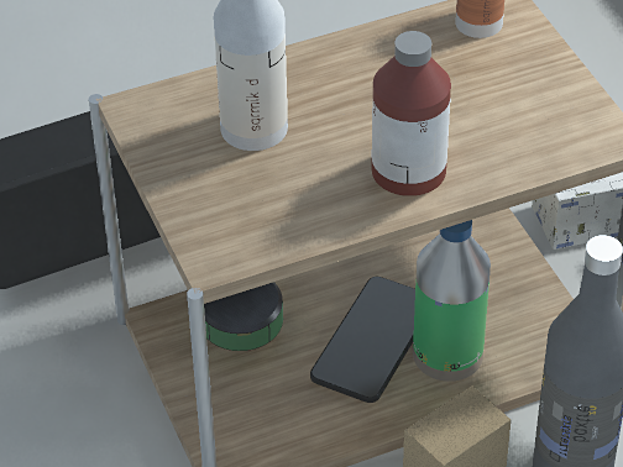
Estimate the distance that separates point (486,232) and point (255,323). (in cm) 29
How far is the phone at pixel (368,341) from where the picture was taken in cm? 184
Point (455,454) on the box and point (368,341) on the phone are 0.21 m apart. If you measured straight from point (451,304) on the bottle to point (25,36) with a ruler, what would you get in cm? 73
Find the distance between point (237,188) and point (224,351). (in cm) 29
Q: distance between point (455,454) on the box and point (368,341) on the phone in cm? 21
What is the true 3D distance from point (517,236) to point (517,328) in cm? 13
